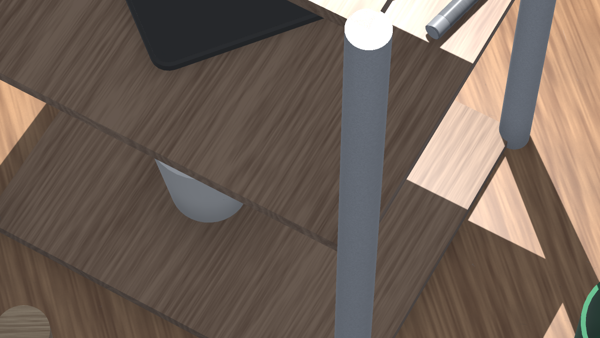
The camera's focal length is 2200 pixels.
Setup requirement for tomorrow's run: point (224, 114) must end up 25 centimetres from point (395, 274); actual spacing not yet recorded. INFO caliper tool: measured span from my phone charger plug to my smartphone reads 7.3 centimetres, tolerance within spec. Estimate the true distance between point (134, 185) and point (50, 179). 6 centimetres
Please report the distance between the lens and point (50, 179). 147 centimetres
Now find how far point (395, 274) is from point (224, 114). 26 centimetres
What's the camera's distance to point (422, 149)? 121 centimetres
